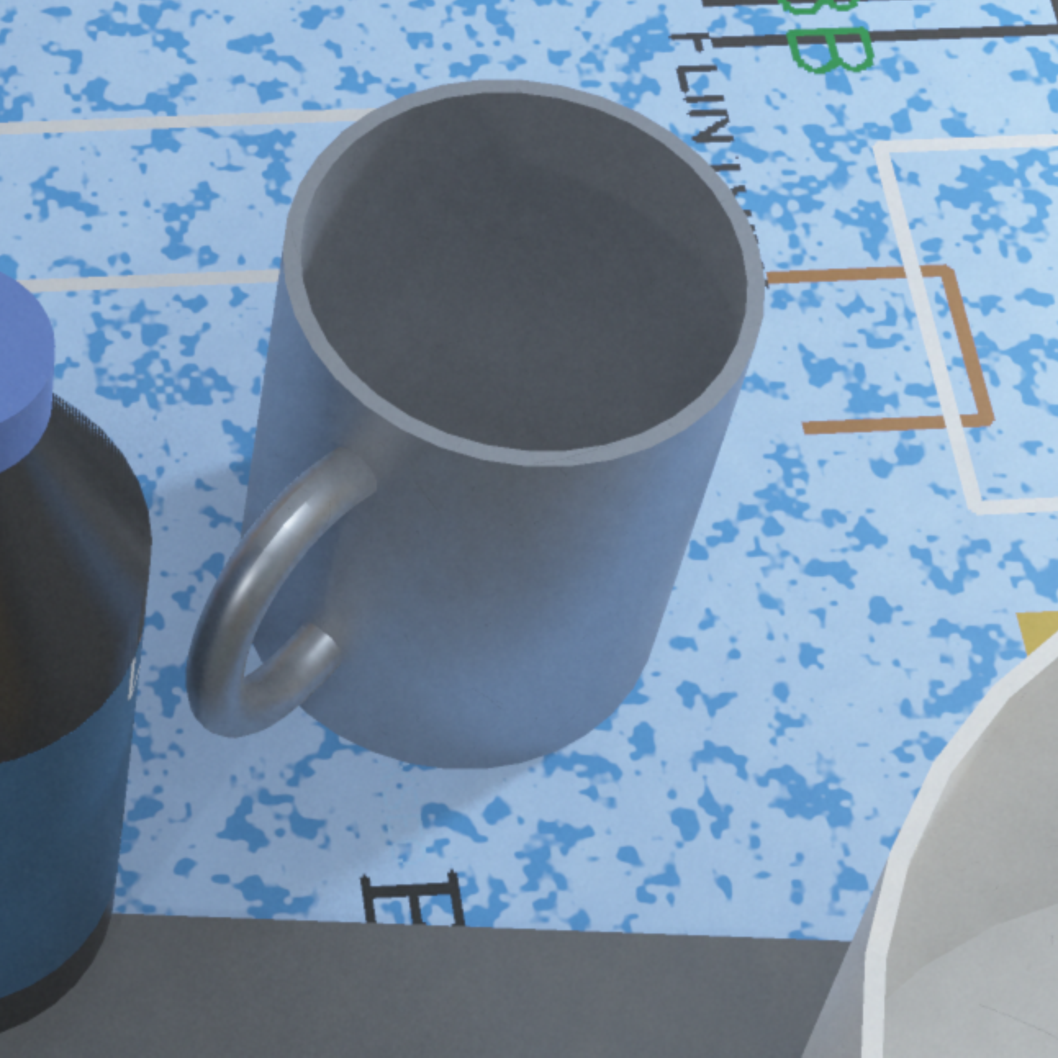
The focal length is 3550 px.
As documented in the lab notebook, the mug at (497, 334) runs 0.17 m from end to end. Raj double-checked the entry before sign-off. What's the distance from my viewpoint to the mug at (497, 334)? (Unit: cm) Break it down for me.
Actual size = 17.0 cm (from the question)
Endpoints: (412, 762), (565, 88)
Size in pixels = sqrt((565 - 412)**2 + (762 - 88)**2) = 691 px
Distance from the camera = focal length * actual size / size in pixels = 3550 * 17.0 / 691 = 87.3 cm
